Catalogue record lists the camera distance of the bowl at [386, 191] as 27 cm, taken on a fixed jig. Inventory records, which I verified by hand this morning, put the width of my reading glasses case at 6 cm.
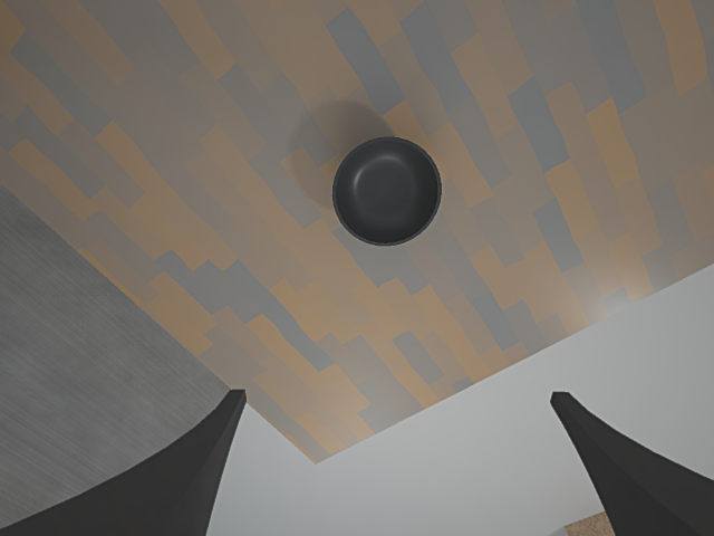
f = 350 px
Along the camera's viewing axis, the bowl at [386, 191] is 27 cm out.
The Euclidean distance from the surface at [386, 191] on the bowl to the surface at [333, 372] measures 19 cm.
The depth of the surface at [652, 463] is 6 cm.
